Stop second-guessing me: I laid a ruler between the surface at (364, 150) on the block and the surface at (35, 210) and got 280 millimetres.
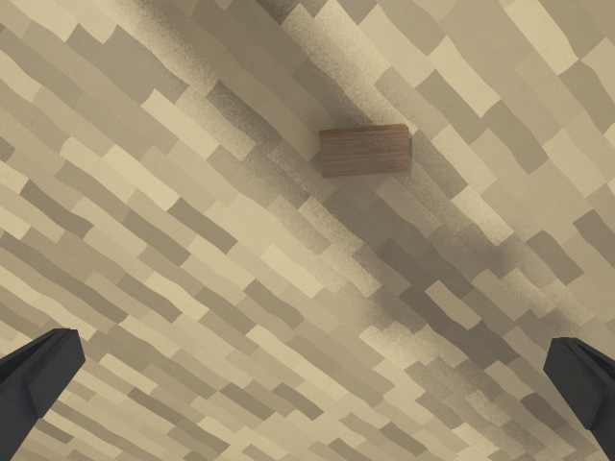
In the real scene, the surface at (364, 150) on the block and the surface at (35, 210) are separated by 280 millimetres, point to point.
